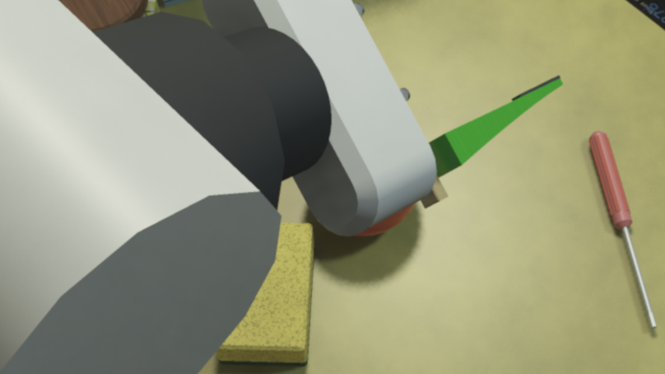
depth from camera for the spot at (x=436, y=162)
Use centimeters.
49.8 centimeters.
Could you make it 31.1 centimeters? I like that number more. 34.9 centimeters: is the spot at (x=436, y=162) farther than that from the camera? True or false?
True.
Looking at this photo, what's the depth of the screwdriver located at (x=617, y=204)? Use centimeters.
91.8 centimeters.
